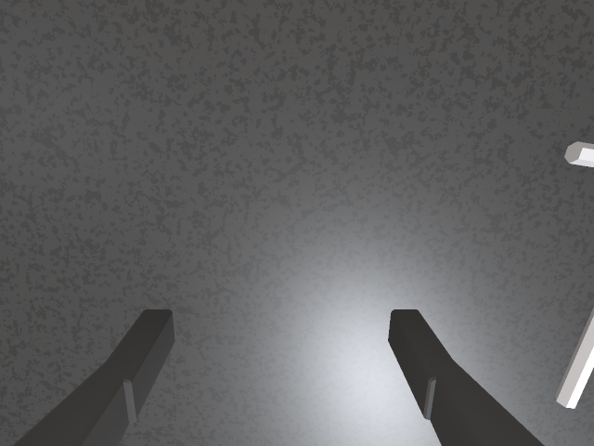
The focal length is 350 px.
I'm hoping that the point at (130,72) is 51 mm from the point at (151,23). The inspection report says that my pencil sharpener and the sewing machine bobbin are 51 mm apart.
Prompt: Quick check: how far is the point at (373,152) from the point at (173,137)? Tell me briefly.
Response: Approximately 57 mm.

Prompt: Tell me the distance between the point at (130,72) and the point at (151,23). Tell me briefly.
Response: Around 14 mm, point to point.

